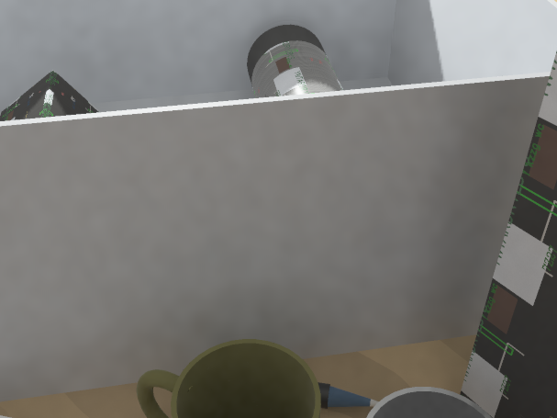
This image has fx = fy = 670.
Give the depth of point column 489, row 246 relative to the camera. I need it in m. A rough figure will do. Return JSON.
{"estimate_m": 0.45}
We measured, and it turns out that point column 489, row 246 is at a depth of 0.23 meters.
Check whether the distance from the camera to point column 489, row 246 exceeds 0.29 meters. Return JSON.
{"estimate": false}
